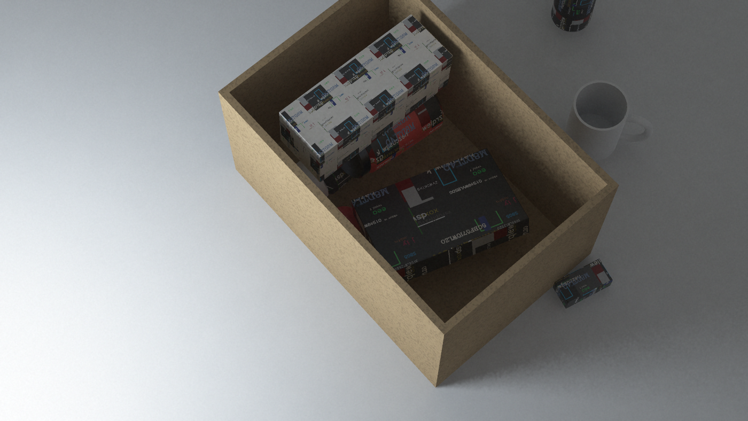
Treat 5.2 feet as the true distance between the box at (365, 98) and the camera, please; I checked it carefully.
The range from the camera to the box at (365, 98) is 5.2 feet.
